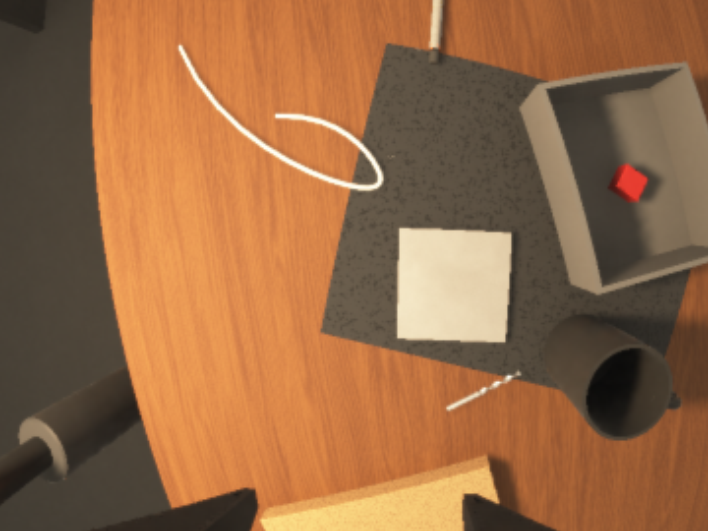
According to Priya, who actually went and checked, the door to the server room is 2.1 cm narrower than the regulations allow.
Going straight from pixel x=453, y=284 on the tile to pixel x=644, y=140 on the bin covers 21.9 cm.
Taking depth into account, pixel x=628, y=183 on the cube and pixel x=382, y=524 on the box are 37.8 cm apart.
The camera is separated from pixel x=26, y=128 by 122.2 cm.
